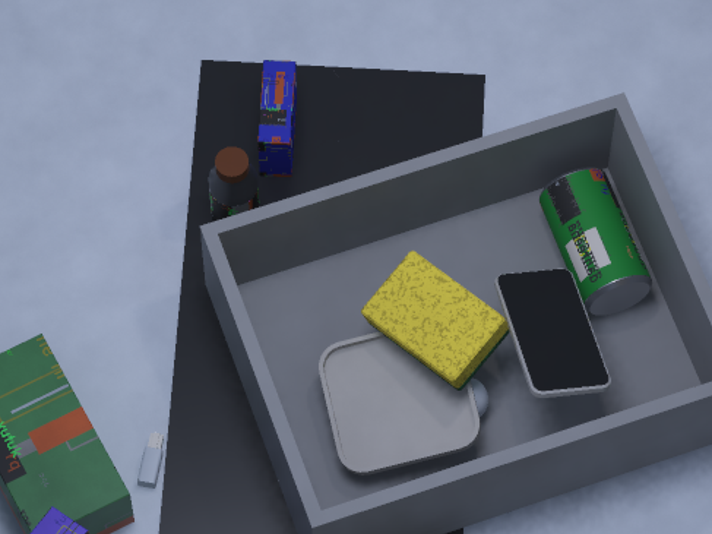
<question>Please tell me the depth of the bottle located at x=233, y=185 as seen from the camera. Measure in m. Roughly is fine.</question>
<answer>3 m</answer>
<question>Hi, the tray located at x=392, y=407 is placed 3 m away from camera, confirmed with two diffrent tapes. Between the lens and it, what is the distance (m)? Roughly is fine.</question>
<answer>3 m</answer>
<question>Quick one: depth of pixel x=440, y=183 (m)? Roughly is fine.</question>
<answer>3 m</answer>
